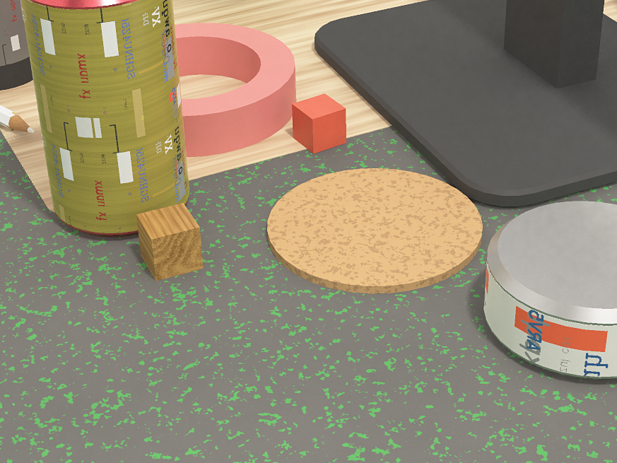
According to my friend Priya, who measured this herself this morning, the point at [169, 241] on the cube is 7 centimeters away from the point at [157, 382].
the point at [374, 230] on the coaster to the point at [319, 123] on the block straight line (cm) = 8
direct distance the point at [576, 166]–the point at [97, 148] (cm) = 21
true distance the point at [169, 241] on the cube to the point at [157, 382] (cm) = 7
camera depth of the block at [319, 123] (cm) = 62
